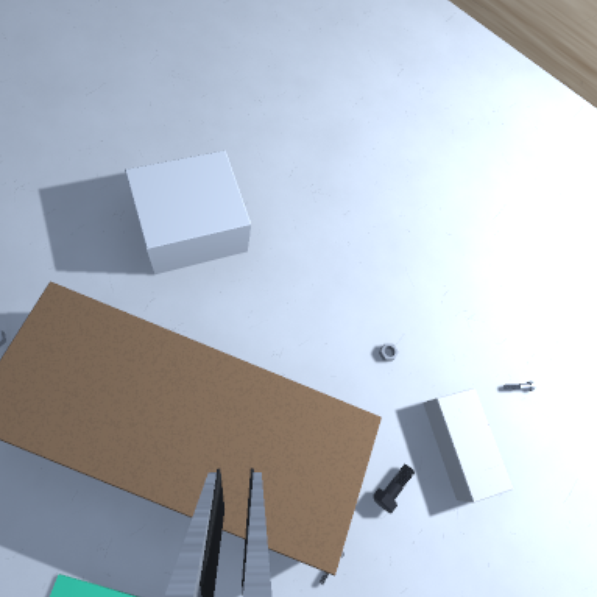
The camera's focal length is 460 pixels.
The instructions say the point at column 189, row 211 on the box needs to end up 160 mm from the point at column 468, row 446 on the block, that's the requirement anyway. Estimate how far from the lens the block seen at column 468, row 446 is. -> 337 mm
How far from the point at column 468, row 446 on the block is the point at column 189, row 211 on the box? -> 267 mm
